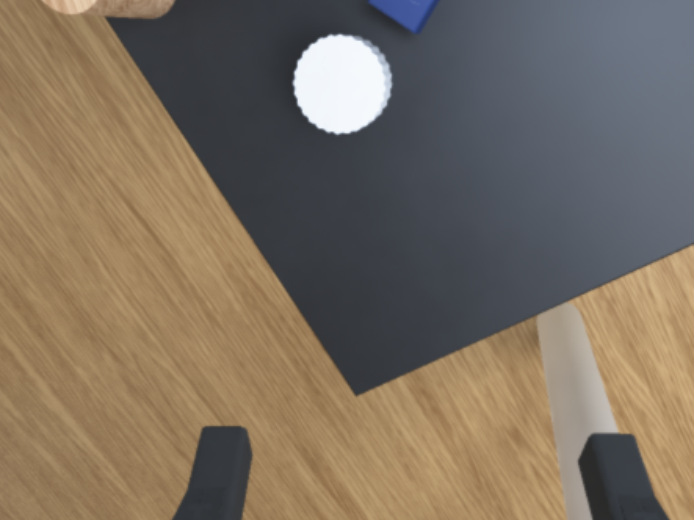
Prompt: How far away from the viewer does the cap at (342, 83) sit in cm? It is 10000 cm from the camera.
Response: 10000 cm can't be right. It looks like about 34 cm.

